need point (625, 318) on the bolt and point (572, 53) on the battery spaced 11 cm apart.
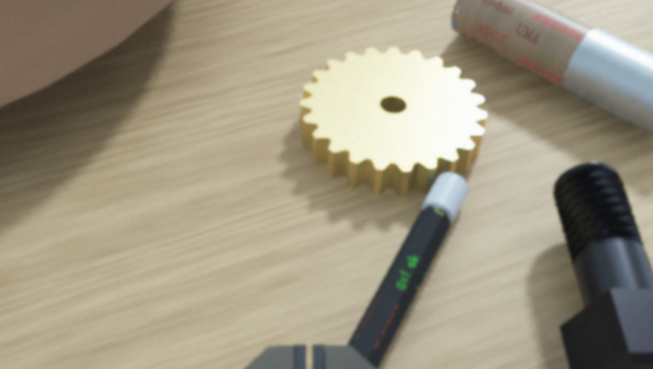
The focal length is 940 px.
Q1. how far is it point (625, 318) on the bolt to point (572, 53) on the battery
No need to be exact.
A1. Close to 9 cm.

